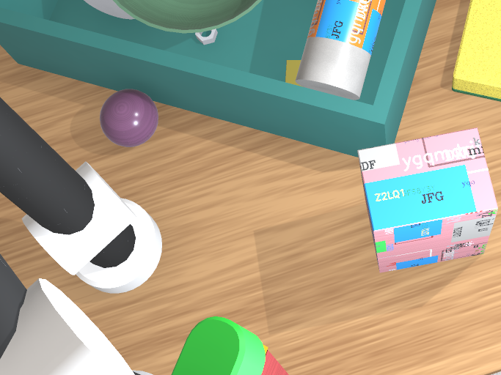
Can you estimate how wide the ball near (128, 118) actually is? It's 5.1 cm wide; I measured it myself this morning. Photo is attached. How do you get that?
Physical size = 5.1 cm, as given
No estimate is needed, so the answer is 5.1 cm.
